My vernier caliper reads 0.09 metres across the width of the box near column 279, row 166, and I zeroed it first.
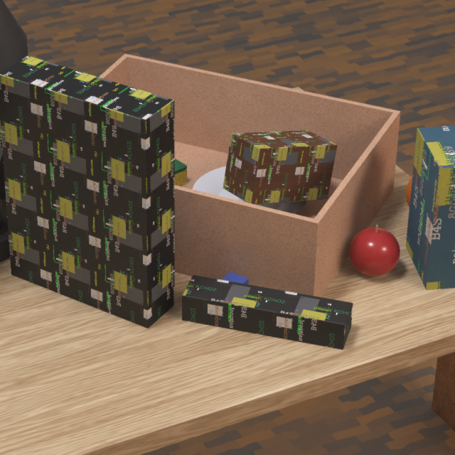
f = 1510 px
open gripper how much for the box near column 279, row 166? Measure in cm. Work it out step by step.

Actual size ≈ 9.0 cm (your figure)
No estimate is needed, so the answer is 9.0 cm.
